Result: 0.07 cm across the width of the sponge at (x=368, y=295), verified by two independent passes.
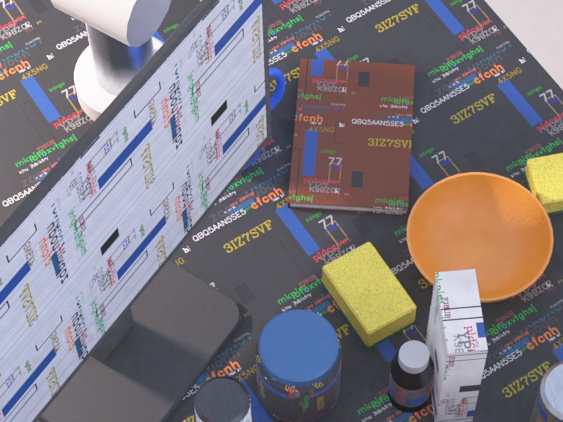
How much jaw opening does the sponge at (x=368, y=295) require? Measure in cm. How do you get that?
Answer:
0.07 cm can't be right, so I'll go by the picture.
Depth ≈ 177.3 cm
Edge pixels: (342, 313), (394, 276)
Span in the image = √((394 - 342)² + (313 - 276)²) = 64 px
Focal length ≈ 1700 px
Actual span = depth · span in the image / focal length = 177.3 · 64 / 1700 = 6.7 cm
